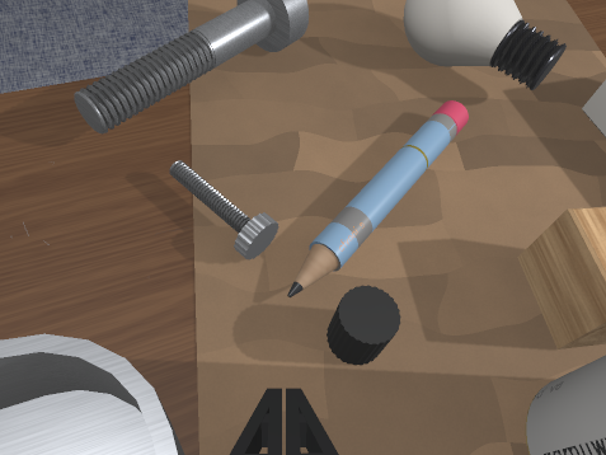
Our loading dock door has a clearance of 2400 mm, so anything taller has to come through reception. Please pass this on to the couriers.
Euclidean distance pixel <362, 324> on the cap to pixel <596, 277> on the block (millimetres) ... 86
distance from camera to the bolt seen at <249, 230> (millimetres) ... 183
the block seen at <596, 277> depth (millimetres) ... 171
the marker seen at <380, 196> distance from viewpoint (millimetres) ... 204
